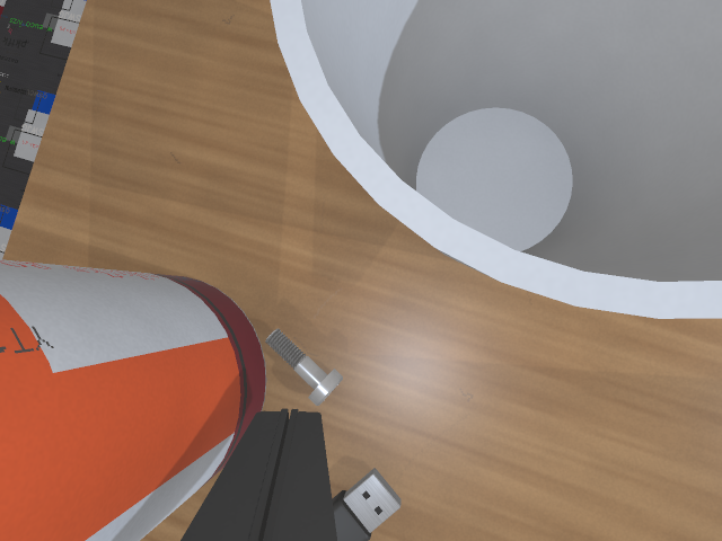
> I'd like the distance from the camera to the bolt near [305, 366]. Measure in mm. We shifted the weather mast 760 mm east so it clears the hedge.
About 122 millimeters.
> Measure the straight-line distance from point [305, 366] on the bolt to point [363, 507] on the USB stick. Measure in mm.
About 43 millimeters.
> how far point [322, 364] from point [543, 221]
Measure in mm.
About 79 millimeters.
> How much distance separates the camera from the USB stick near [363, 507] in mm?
About 118 millimeters.
